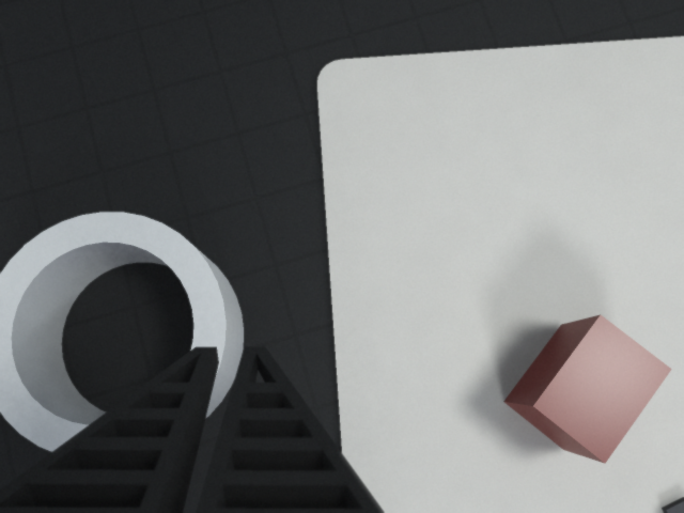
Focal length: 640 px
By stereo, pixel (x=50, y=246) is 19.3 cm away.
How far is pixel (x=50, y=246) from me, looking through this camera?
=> The distance from the camera to pixel (x=50, y=246) is 19.3 cm.
